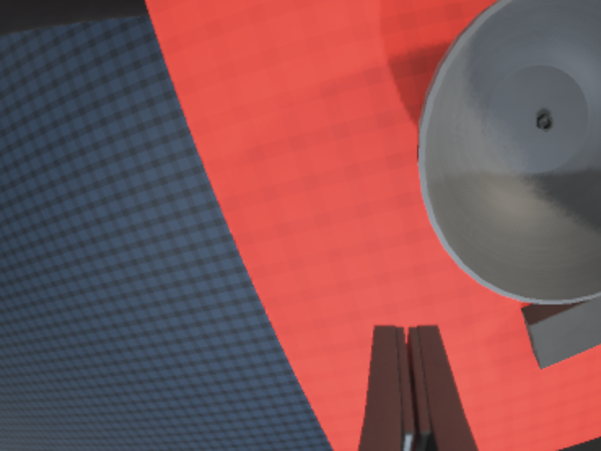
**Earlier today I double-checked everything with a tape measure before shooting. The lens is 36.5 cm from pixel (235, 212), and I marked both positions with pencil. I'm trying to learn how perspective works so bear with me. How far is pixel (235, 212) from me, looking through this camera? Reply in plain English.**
Depth: 36.5 cm.

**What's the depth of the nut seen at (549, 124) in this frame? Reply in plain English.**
It's 29.6 cm away.

